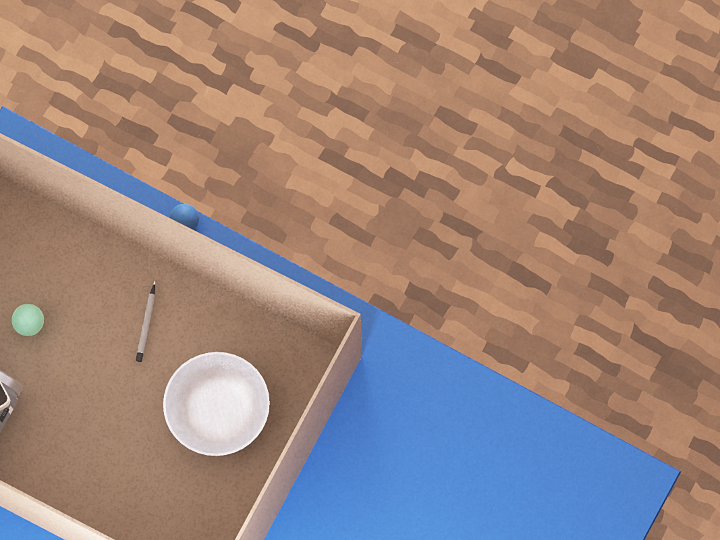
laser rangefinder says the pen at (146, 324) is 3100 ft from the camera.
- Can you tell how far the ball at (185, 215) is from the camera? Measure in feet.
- 12.5 ft
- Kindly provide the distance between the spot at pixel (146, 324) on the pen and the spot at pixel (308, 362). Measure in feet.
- 0.7 ft
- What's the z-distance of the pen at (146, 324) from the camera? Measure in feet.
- About 12.5 ft, going by the photo. Is 3100 ft a typo?
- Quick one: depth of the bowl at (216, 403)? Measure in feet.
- 12.4 ft
